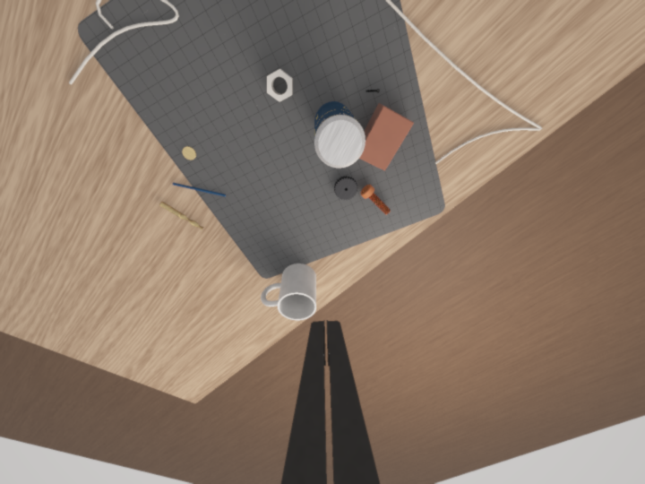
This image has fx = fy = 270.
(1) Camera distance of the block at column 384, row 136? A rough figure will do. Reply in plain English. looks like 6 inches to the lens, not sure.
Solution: I'd estimate 15 inches.
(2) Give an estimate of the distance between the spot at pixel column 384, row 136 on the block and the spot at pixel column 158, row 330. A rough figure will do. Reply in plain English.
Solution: Estimated: 25 inches.
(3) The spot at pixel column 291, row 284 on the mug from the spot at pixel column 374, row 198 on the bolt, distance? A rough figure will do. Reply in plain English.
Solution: Estimated: 8 inches.
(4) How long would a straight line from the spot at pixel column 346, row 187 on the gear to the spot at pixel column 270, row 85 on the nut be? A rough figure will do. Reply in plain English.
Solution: That's roughly 7 inches.
